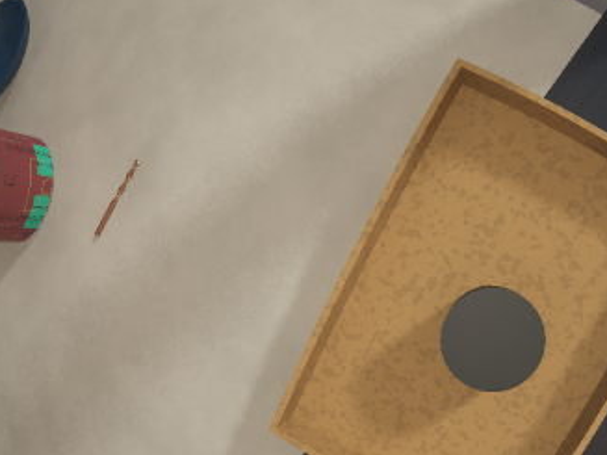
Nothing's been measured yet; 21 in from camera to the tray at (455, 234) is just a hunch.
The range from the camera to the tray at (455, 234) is 8.2 in.
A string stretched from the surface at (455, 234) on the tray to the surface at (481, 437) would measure 3.8 in.
